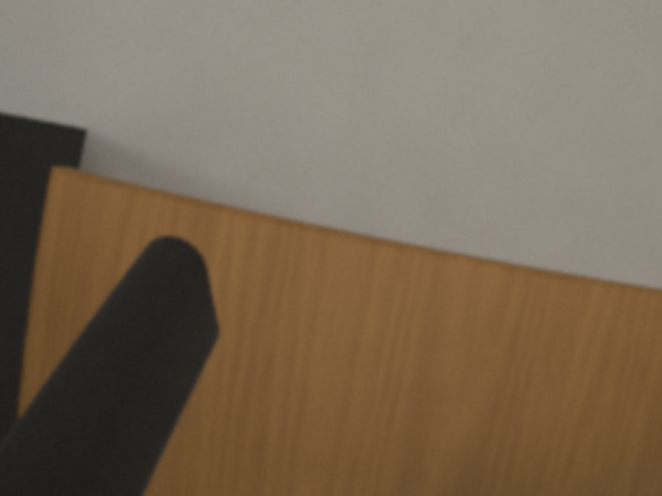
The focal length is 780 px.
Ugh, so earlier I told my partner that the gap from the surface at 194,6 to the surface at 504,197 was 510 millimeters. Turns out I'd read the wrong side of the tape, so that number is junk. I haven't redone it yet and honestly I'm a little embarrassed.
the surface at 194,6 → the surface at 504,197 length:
519 millimeters
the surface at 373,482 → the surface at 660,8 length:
965 millimeters
